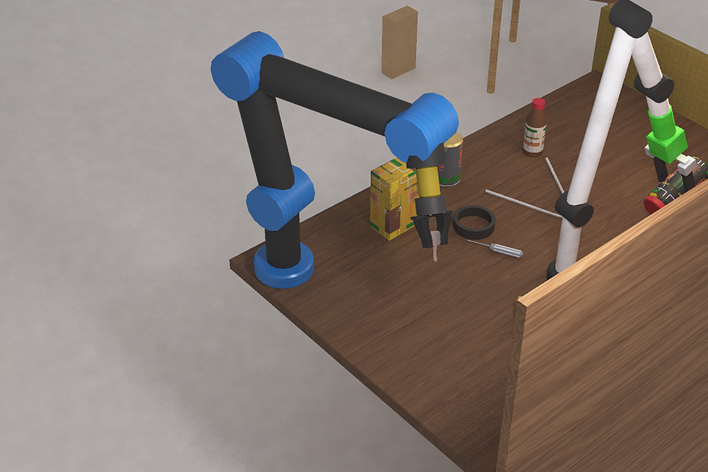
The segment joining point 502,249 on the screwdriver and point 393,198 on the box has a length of 0.26 m.
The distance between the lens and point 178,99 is 4.22 m.
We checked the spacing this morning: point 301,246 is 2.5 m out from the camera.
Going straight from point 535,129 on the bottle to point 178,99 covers 1.82 m.
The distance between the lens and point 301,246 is 2.5 m.
